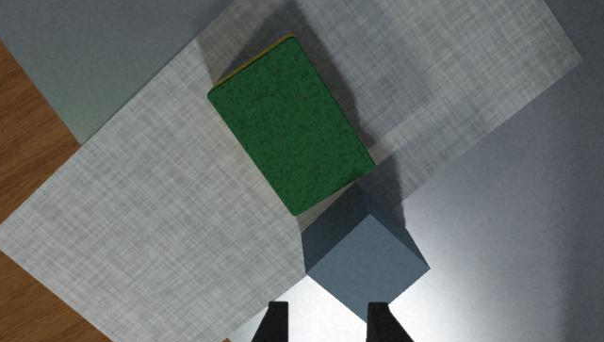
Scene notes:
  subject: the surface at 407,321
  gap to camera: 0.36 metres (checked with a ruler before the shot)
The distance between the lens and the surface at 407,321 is 0.36 metres.
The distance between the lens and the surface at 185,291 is 0.34 metres.
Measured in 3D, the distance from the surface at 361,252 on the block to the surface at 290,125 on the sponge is 0.08 metres.
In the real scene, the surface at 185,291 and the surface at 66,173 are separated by 0.11 metres, point to point.
